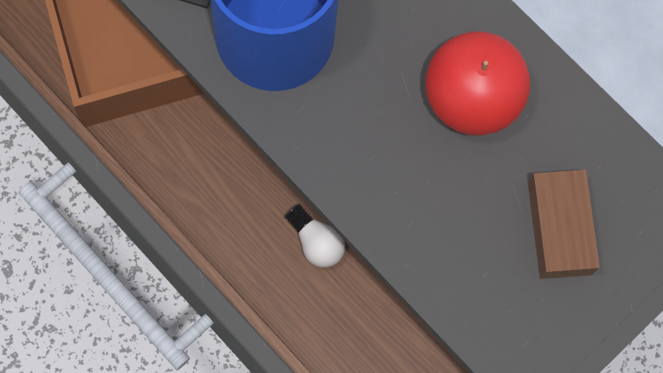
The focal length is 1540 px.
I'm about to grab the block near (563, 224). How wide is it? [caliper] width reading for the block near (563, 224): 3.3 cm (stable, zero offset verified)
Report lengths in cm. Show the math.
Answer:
True size ~ 3.3 cm (as stated)
There's nothing to calculate: the width is 3.3 cm.
